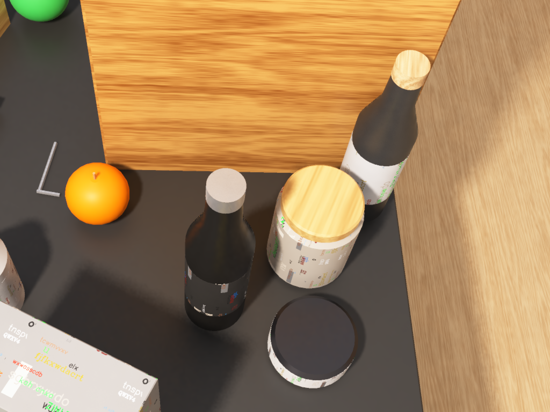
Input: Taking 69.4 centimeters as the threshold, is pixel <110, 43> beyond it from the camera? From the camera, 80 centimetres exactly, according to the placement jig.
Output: yes
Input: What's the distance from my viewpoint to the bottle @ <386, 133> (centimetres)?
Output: 85.3 centimeters
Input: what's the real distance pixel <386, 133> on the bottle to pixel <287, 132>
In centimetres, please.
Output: 15.2 centimeters
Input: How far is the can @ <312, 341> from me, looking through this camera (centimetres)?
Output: 88 centimeters
